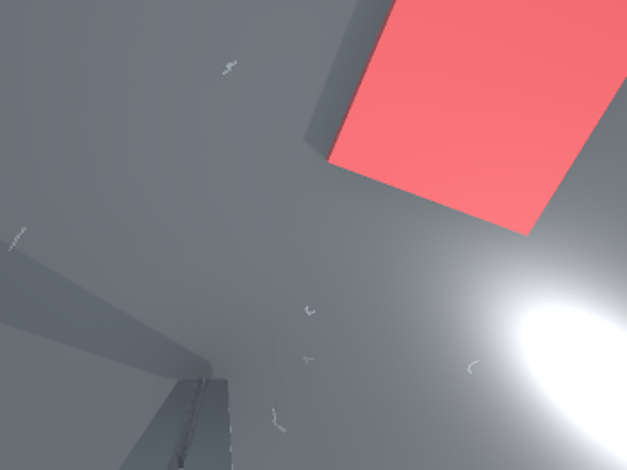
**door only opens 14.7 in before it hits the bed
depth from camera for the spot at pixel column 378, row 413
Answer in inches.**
approximately 6.3 in

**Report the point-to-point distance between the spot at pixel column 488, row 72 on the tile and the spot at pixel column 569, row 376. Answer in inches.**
approximately 4.9 in

